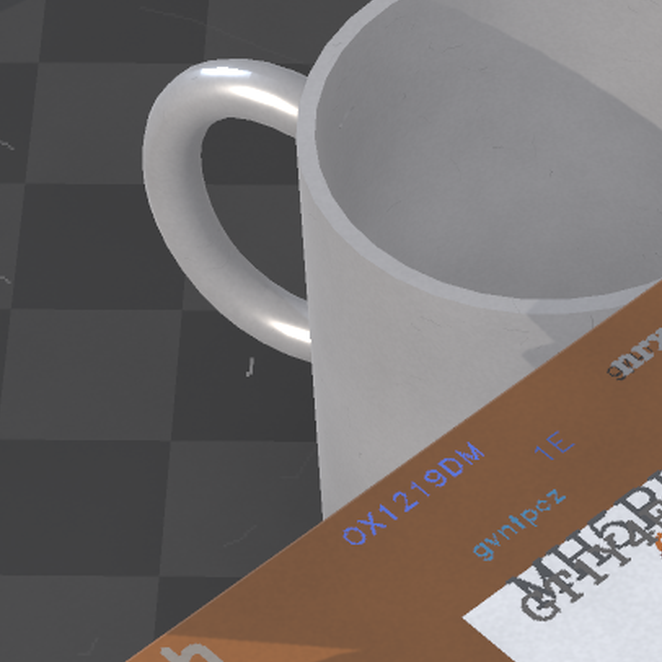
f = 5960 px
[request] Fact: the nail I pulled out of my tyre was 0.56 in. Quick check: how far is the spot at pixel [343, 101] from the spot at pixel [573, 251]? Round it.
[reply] 3 in
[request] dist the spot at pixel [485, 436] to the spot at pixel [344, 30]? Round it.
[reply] 8 in
